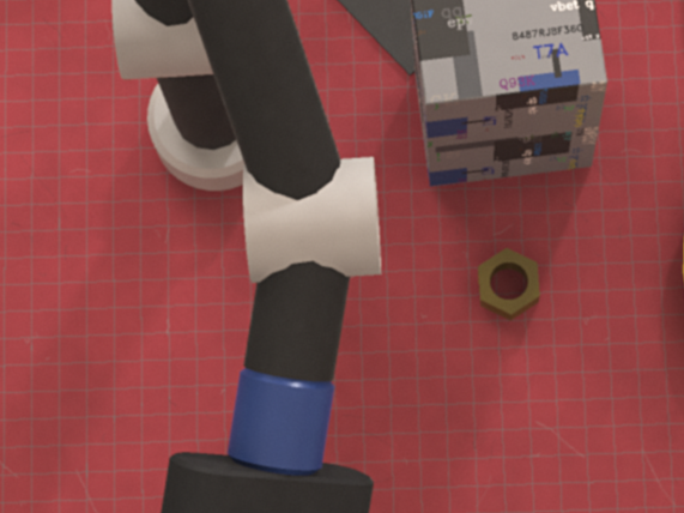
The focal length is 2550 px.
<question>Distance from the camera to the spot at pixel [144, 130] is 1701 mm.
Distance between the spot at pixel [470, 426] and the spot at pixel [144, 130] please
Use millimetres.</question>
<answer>About 293 mm.</answer>
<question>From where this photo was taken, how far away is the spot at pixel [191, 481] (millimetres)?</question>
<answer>About 1347 mm.</answer>
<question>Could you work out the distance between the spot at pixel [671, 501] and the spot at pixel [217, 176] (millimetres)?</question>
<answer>About 359 mm.</answer>
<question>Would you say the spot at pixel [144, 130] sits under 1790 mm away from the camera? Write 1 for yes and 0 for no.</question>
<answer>1</answer>
